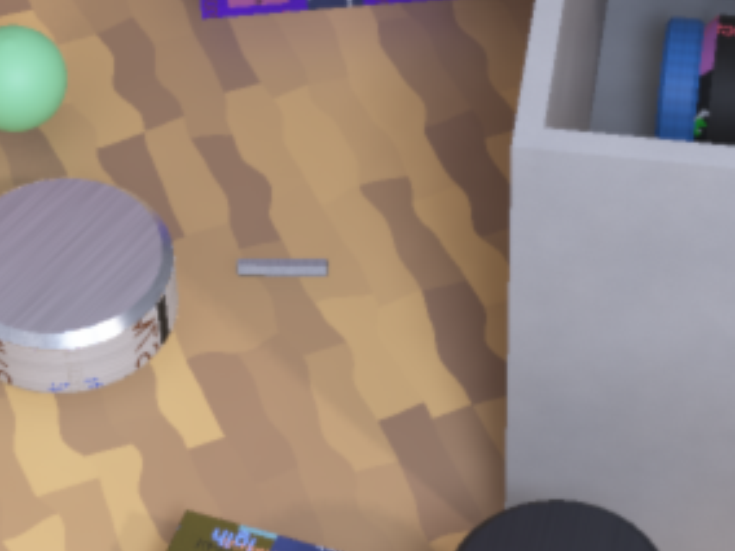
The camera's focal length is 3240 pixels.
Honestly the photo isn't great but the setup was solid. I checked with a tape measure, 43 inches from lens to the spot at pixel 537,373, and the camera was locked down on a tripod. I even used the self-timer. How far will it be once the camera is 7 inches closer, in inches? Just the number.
36
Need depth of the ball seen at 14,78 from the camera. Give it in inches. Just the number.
50.4
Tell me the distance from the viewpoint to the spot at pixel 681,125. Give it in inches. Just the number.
49.1
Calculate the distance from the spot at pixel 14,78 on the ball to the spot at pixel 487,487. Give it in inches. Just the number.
10
